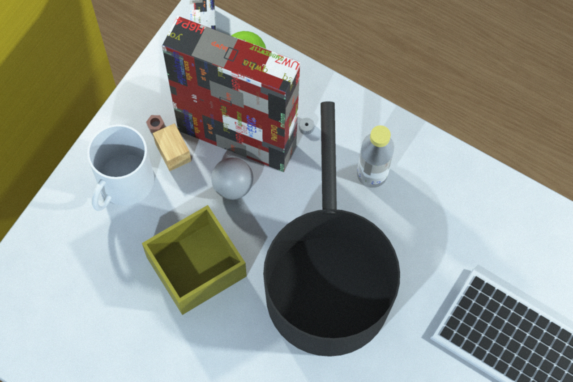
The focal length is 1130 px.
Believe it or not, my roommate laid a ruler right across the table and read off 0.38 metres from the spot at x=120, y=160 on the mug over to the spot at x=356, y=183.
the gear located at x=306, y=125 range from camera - 1.85 metres
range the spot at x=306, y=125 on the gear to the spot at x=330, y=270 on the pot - 0.25 metres
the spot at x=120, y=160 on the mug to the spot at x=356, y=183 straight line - 0.38 metres
